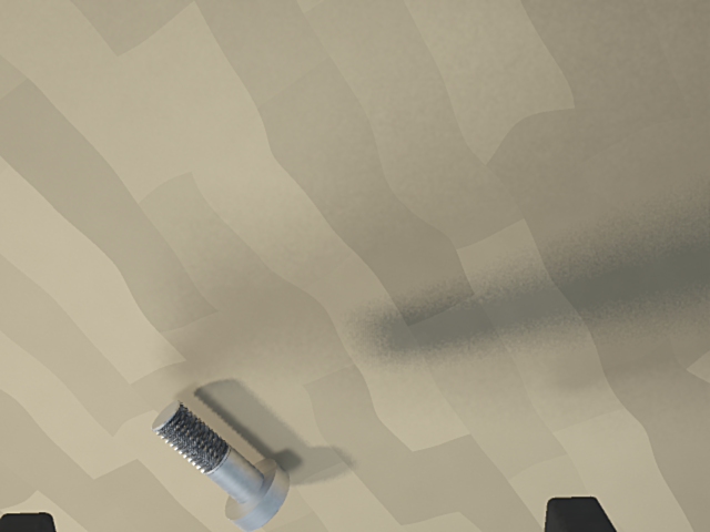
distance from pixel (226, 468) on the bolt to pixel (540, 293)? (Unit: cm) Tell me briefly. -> About 9.2cm.
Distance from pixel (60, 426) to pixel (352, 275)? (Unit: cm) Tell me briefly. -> It's about 10cm.
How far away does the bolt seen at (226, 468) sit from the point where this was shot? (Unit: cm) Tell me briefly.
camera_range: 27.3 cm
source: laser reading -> 27.3cm, as you mentioned.
